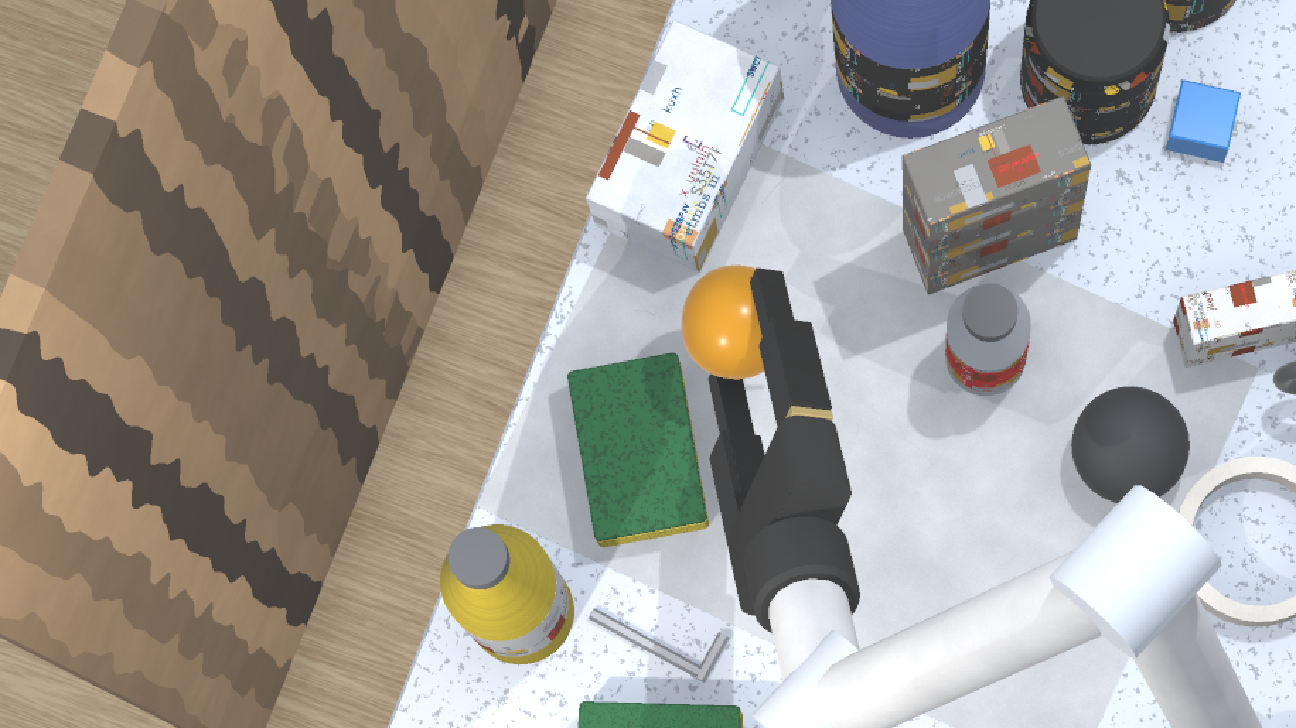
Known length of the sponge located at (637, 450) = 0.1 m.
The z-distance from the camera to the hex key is 2.17 m.
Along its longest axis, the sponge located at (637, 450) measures 0.1 m.
